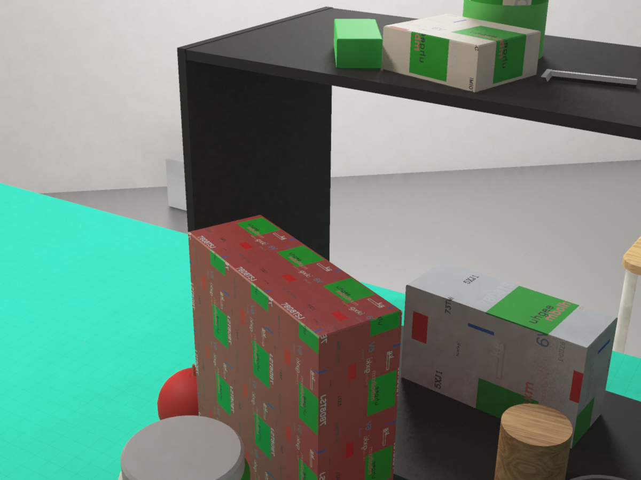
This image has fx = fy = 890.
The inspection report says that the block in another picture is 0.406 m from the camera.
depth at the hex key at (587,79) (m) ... 0.578
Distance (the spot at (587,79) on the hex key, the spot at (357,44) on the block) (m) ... 0.153
